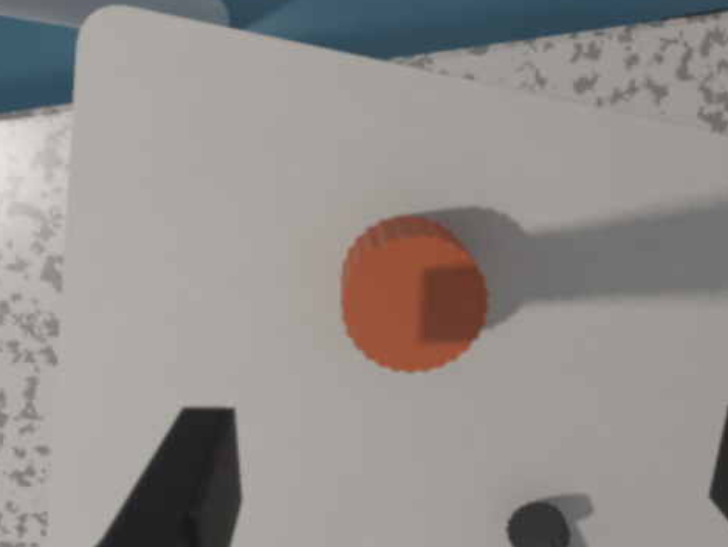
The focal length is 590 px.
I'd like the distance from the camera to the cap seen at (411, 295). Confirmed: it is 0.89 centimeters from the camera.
0.89 centimeters can't be right. It looks like about 15 centimeters.
